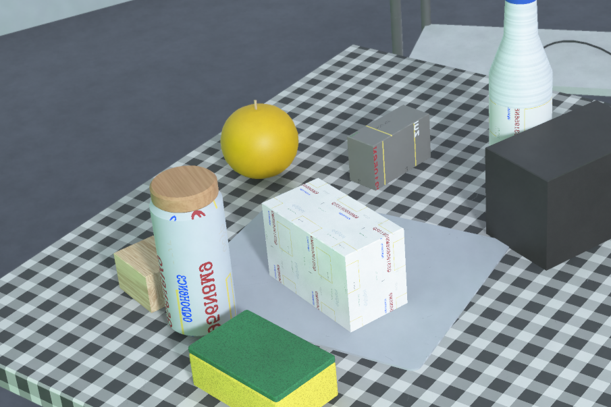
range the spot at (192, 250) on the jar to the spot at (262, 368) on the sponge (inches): 4.9
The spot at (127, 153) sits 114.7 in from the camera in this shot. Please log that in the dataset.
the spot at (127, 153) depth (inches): 114.7
